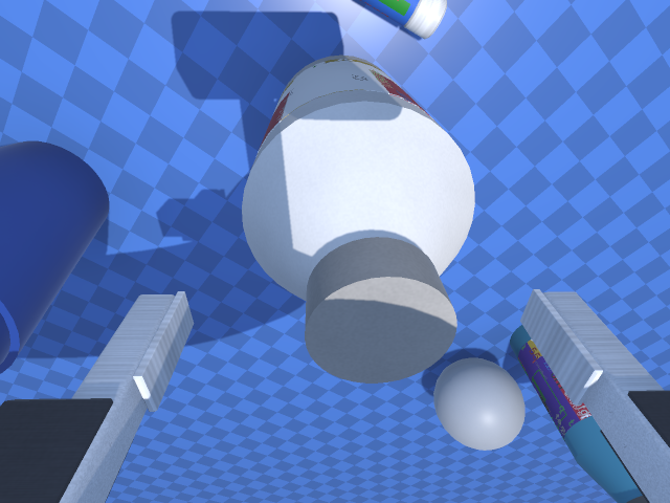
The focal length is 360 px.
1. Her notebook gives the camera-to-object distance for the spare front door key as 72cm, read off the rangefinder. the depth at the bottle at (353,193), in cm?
Close to 8cm.
